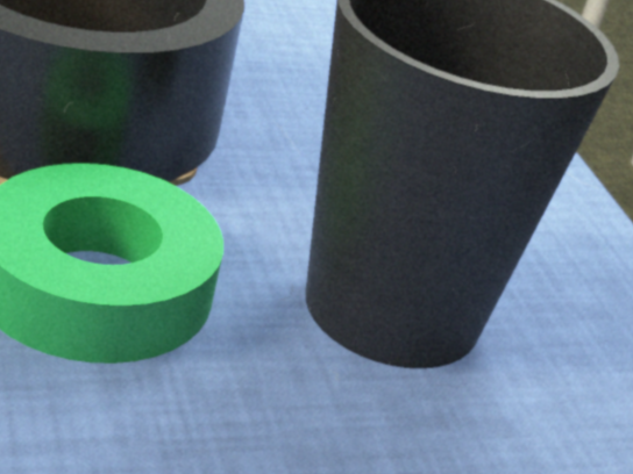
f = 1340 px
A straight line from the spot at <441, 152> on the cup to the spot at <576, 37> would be 6.4 cm long.
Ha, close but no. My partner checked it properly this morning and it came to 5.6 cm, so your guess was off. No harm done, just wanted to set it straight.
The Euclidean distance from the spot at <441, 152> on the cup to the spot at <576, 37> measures 5.6 cm.
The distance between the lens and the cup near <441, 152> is 28.4 cm.
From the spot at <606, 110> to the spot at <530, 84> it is 183.2 cm.
